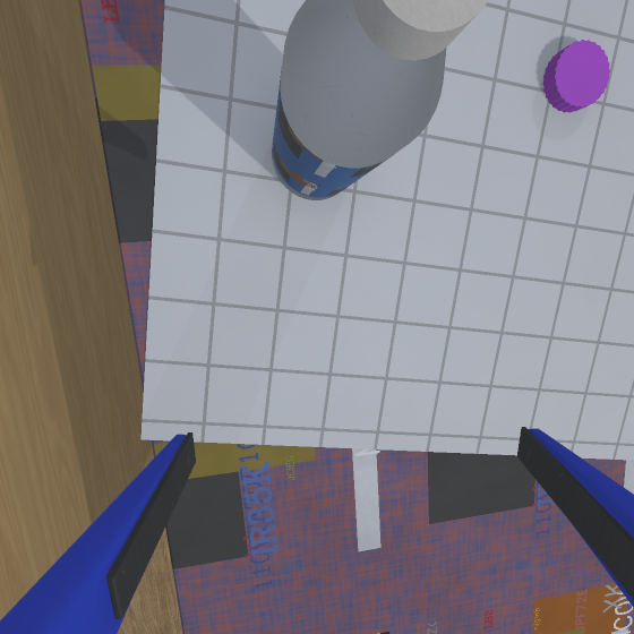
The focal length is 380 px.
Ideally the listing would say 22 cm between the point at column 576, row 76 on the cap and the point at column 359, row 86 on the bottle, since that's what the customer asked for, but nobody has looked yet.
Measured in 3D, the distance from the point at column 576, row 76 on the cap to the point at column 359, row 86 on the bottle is 24 cm.
